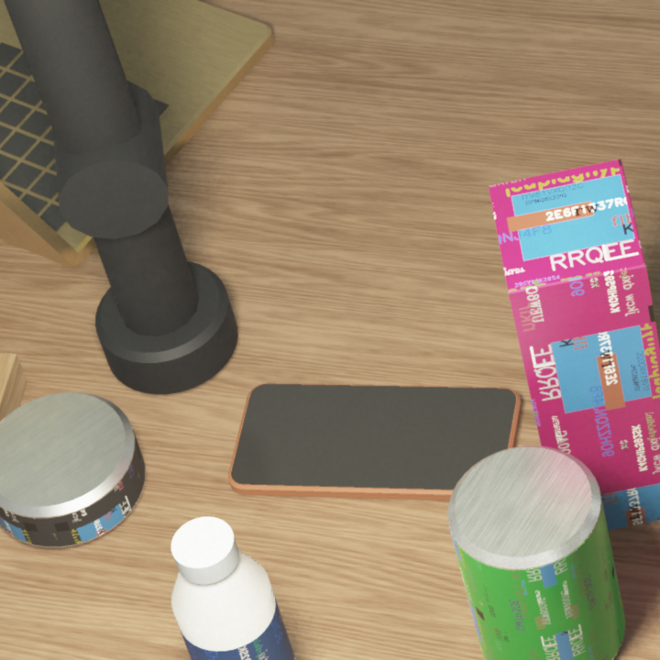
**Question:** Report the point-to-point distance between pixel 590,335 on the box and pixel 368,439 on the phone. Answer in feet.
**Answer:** My estimate is 0.7 feet.

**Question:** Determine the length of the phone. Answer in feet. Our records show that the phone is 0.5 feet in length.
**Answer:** 0.5 feet.

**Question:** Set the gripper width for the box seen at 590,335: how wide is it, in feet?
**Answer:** 0.2 feet wide.

